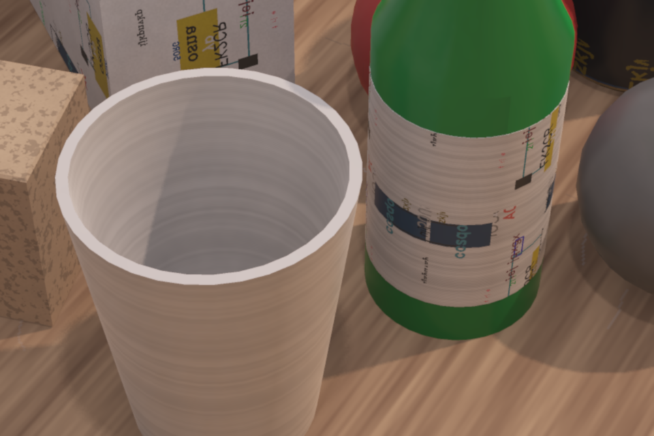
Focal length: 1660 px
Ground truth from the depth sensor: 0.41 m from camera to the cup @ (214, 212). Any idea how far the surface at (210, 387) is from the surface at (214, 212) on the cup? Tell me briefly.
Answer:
I get 0.054 m.
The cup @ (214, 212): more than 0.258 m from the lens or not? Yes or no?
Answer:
yes
